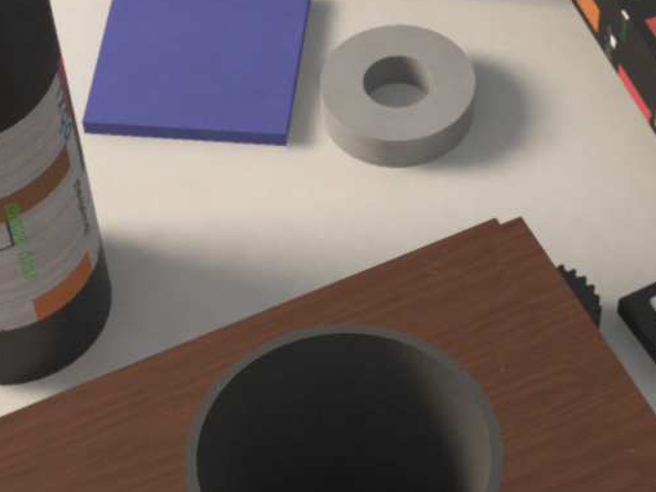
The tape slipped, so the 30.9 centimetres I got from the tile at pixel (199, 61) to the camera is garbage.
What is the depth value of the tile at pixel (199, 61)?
96 centimetres

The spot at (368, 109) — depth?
92.4 centimetres

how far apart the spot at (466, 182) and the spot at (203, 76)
13.6 centimetres

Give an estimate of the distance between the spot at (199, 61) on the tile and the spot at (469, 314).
36.9 centimetres

